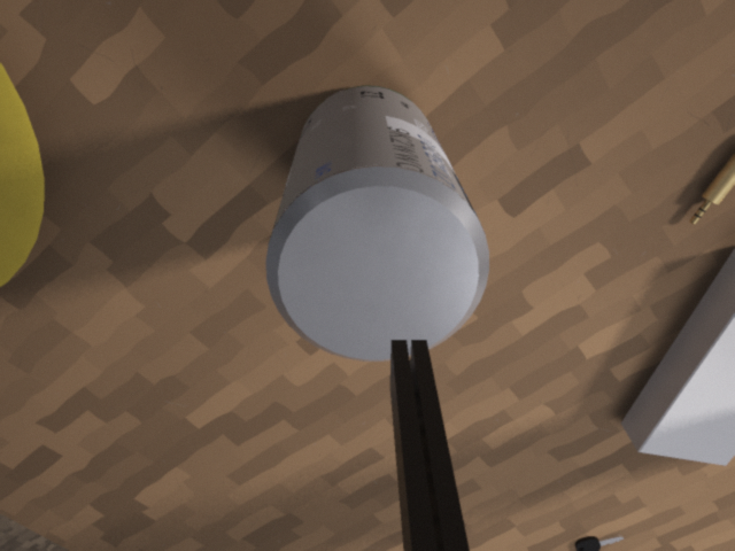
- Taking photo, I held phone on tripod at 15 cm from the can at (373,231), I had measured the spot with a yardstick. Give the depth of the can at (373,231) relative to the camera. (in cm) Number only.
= 15
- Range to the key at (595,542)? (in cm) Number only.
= 43
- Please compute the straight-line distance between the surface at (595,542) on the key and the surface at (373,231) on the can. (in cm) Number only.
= 40.5
